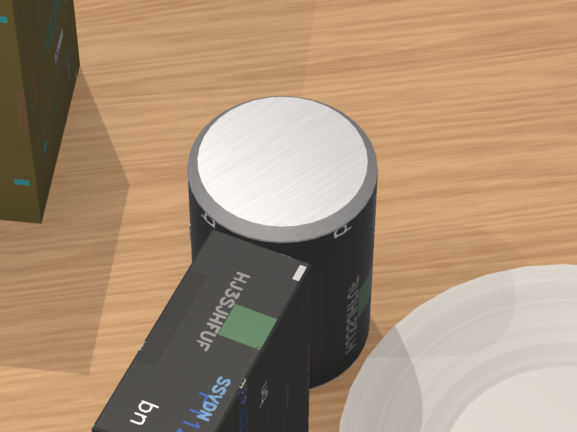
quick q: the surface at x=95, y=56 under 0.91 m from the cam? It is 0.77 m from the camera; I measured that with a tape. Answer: Yes
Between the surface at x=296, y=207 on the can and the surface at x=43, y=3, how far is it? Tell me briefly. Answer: Straight line: 0.12 m.
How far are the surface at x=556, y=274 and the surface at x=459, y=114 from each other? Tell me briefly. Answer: Straight line: 0.08 m.
